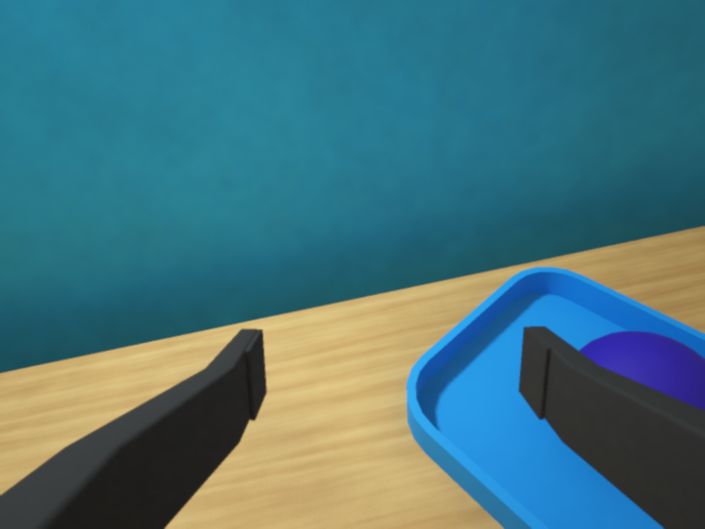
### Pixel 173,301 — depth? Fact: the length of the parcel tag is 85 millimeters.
about 367 millimeters

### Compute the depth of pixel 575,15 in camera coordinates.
about 276 millimeters

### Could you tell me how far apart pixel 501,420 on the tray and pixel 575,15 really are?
about 261 millimeters

